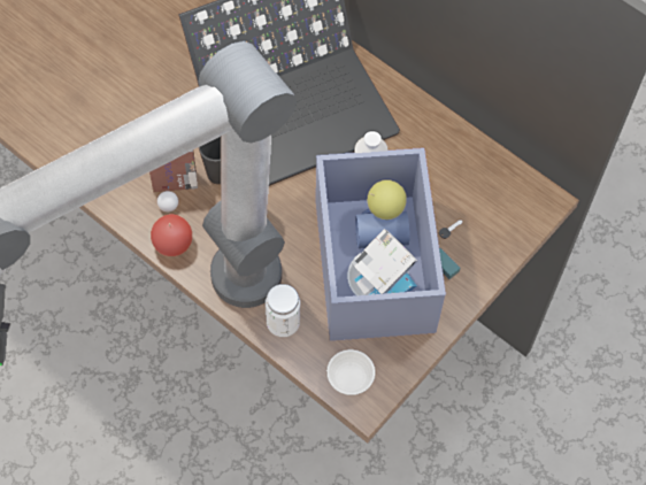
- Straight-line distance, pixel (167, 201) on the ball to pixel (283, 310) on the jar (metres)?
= 0.35
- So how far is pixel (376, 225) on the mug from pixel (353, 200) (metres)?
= 0.11
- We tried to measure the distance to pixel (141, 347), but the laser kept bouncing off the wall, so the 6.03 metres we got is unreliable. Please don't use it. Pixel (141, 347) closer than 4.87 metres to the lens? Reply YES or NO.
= YES
